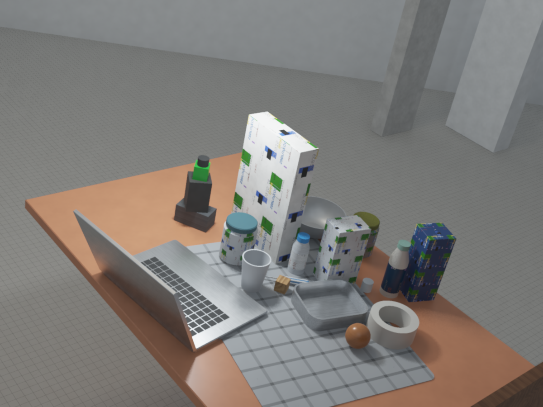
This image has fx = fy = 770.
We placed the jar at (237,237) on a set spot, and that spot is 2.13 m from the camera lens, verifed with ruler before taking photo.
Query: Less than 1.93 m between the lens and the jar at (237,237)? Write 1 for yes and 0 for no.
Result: 0
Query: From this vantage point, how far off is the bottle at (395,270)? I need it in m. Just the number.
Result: 2.14
